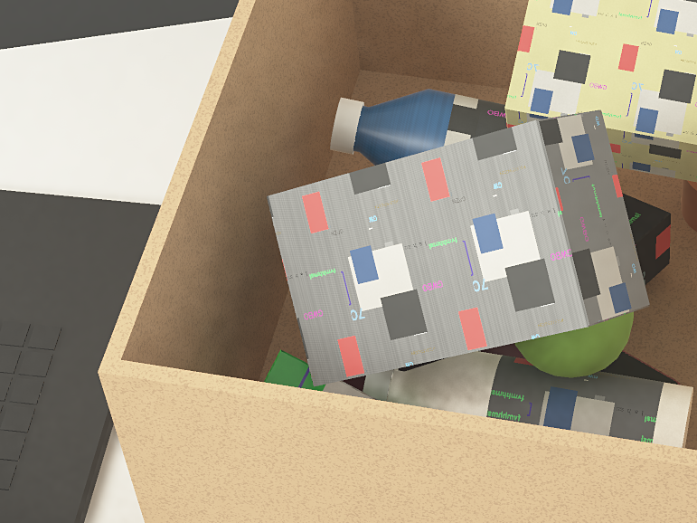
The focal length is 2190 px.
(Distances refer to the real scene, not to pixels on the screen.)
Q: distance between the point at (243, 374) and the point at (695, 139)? 11.2 in
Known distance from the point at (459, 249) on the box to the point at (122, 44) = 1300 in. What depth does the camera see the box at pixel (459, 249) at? 40.3 in
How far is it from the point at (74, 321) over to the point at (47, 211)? 3.4 in
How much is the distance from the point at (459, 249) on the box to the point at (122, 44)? Roughly 18.7 in. The 1300 in figure must have the wrong number or unit.
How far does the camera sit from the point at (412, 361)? 41.2 in
